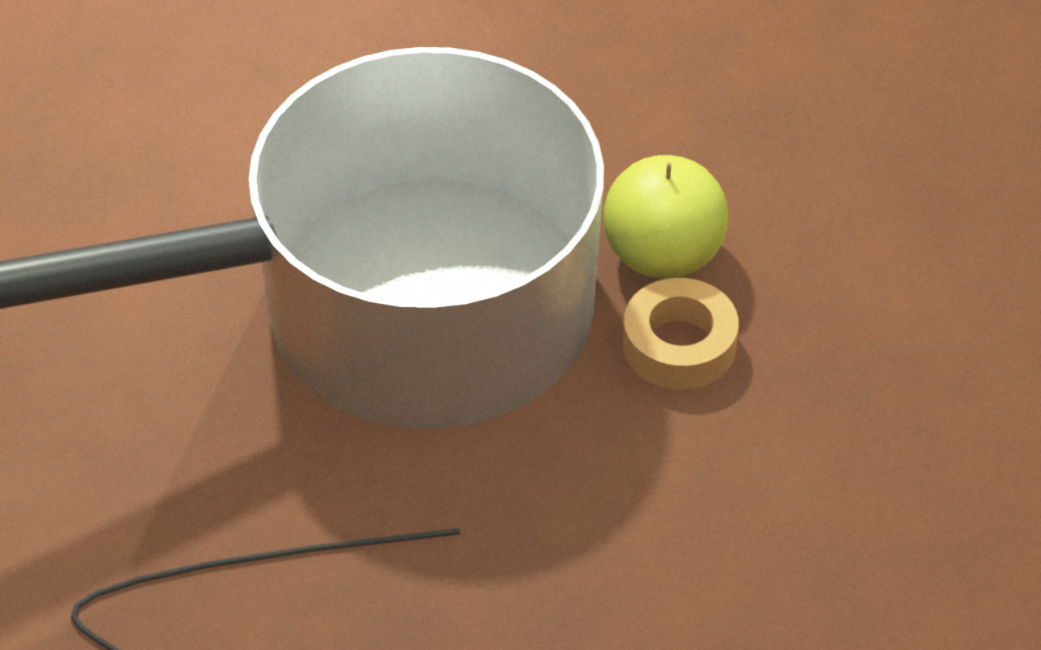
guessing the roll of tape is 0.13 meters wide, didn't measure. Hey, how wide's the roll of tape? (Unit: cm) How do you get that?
Distance from the camera ≈ 136.4 cm
Edge pixels: (624, 331), (737, 336)
Size in pixels = √((737 - 624)² + (336 - 331)²) = 113 px
Focal length ≈ 2770 px
Actual size = distance from the camera · size in pixels / focal length = 136.4 · 113 / 2770 = 5.6 cm
